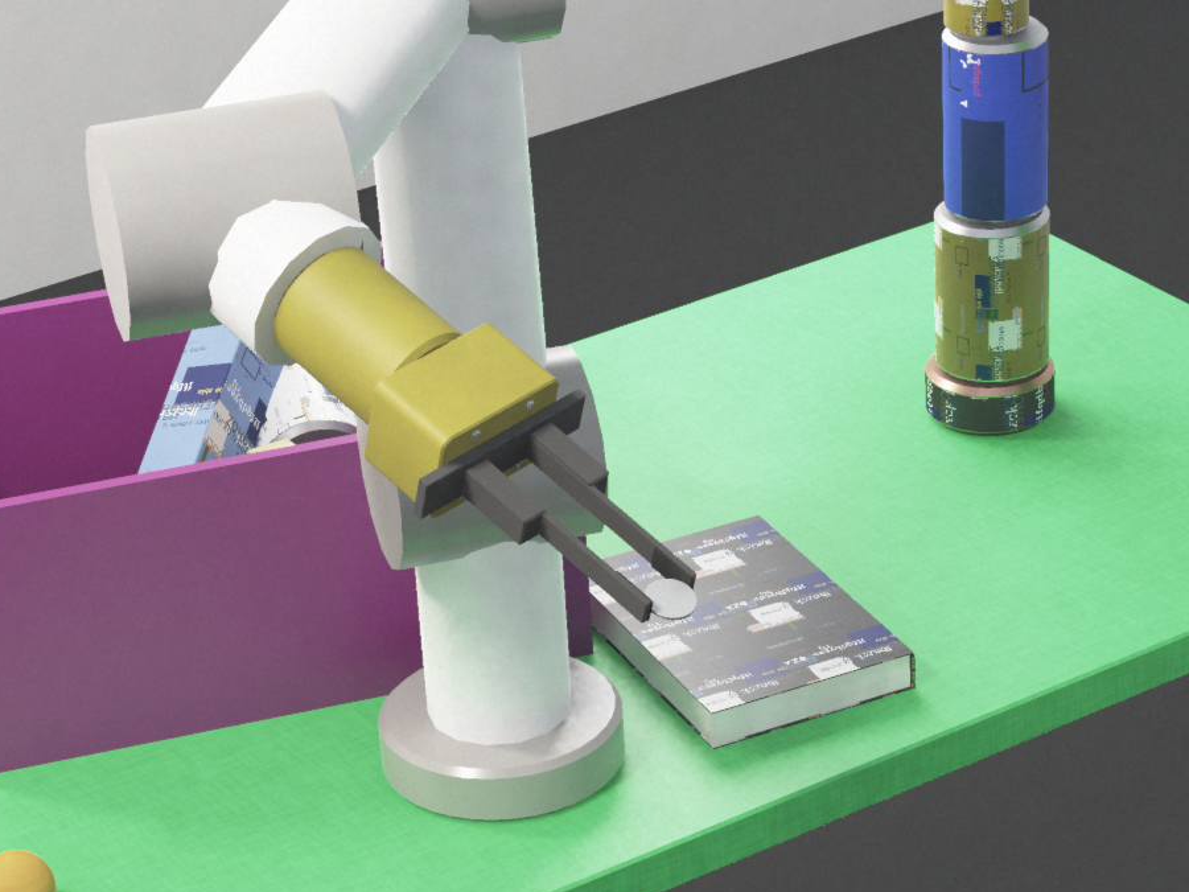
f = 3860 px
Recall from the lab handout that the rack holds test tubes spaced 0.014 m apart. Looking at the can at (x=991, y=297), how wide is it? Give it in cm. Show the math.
Depth ≈ 248.5 cm
Edges: (936, 292), (1048, 292)
Apparent size = 1048 - 936 = 112 px
Actual size = depth * apparent size / focal length = 248.5 * 112 / 3860 = 7.2 cm
